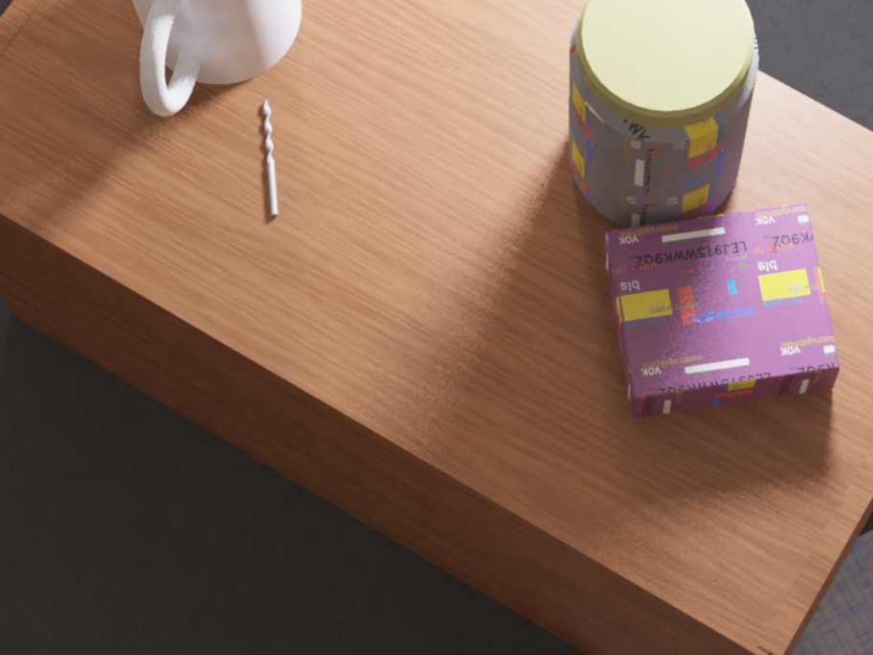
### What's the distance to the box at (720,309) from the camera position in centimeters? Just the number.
99

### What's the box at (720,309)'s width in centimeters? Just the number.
8.7

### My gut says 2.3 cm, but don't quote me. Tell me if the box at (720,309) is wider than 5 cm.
Yes.

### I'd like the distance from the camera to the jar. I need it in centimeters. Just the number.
91.9

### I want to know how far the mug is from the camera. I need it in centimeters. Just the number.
98

